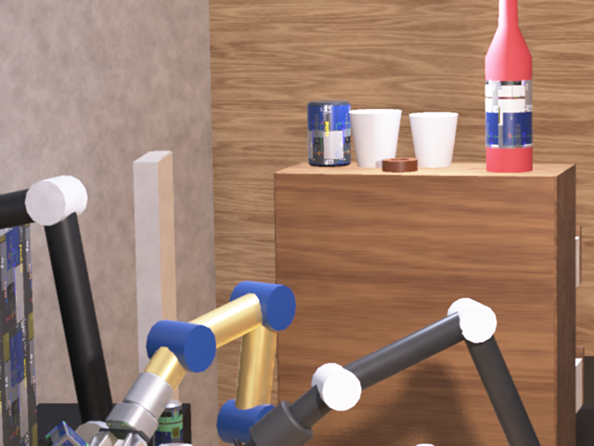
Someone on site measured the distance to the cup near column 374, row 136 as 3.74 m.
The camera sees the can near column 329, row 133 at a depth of 3.77 m.
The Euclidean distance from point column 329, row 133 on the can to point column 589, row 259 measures 2.97 m.
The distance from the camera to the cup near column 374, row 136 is 3.74 m.
